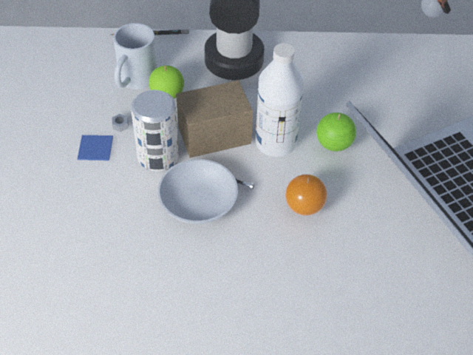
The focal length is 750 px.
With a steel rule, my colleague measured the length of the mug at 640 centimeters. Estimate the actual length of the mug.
That 640 centimeters doesn't fit this picture. I'd estimate 11.1 centimeters.
